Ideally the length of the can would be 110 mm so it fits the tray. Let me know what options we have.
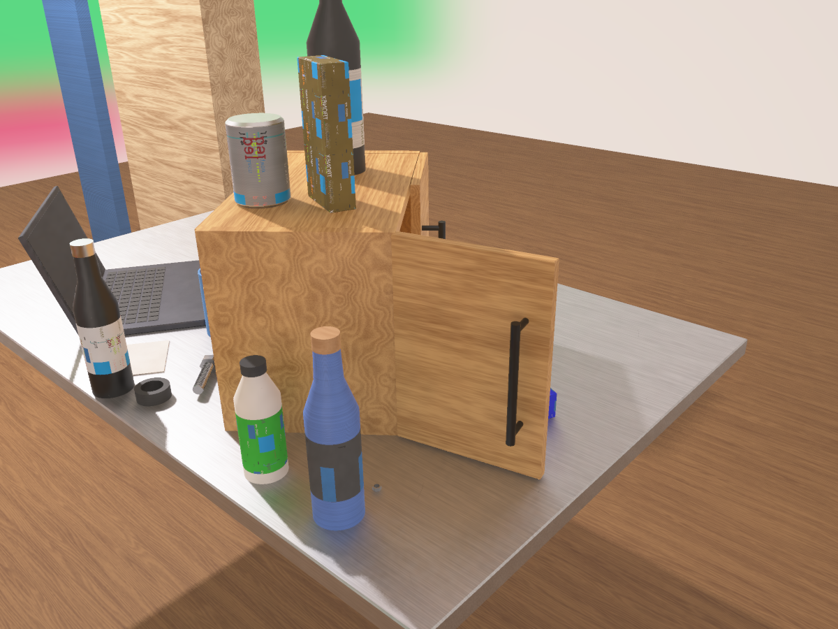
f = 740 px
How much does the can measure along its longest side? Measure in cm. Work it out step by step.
Depth ≈ 94.9 cm
Edges: (253, 113), (264, 207)
Apparent span = √((264 - 253)² + (207 - 113)²) = 95 px
Actual span = depth · apparent span / focal length = 94.9 · 95 / 740 = 12.2 cm
